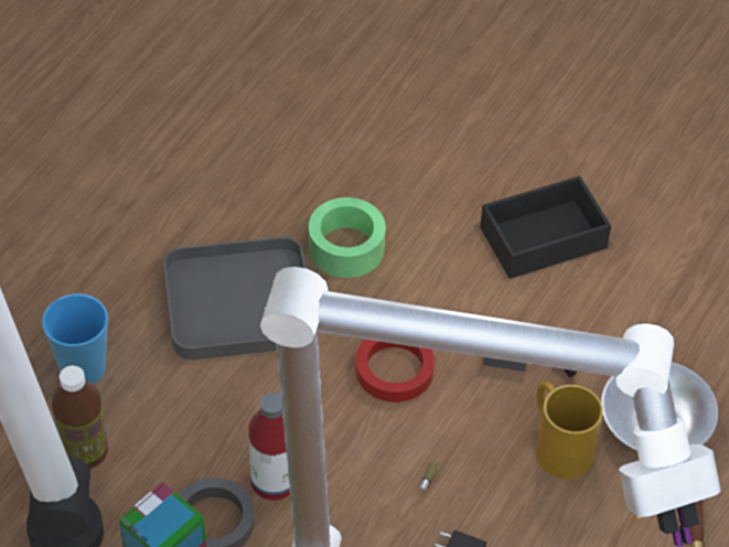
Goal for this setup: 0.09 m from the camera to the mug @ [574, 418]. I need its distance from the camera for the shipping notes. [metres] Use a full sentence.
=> The distance between the lens and the mug @ [574, 418] is 2.54 m.
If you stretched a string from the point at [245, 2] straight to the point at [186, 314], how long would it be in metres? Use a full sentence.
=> The segment joining the point at [245, 2] and the point at [186, 314] has a length of 0.62 m.
